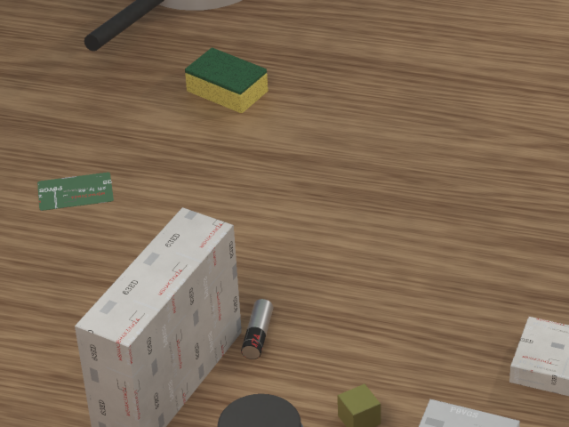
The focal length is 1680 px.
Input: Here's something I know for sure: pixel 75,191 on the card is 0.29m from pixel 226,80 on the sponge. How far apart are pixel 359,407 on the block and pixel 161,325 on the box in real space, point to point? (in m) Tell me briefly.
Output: Straight-line distance, pixel 359,407 on the block to pixel 161,325 on the box: 0.26m.
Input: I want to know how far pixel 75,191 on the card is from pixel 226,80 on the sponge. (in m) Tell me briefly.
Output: As the crow flies, pixel 75,191 on the card to pixel 226,80 on the sponge is 0.29m.
